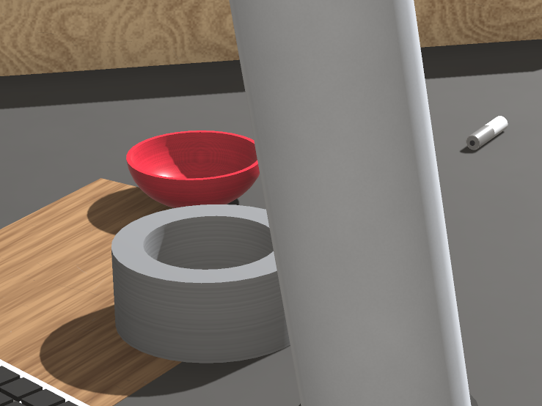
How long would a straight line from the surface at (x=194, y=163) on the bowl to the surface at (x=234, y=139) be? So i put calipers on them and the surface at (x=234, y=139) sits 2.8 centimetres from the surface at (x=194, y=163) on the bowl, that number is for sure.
Between the surface at (x=194, y=163) on the bowl and the surface at (x=234, y=139), the distance is 2.8 centimetres.
